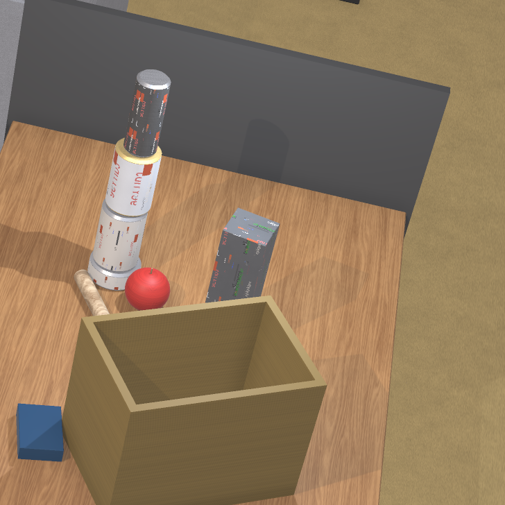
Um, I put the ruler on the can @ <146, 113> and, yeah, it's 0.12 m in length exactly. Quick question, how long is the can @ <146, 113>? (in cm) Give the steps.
Physical size = 12.0 cm (as stated)
So the length is 12.0 cm.
